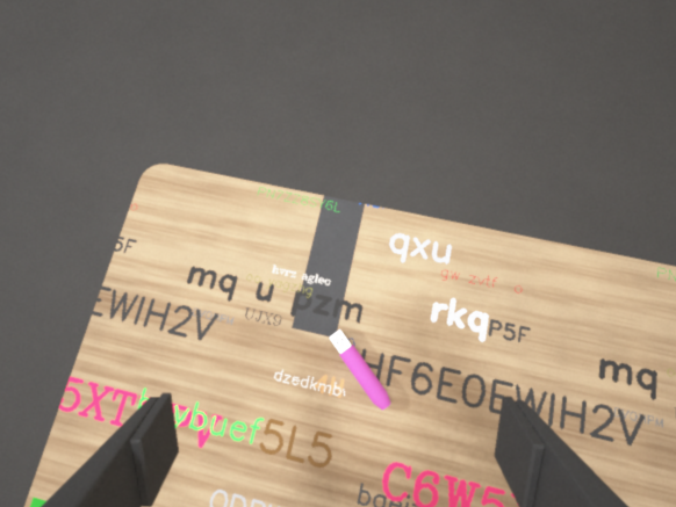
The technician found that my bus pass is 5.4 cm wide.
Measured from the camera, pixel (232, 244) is 26 cm away.
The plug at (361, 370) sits 23.1 cm from the camera.
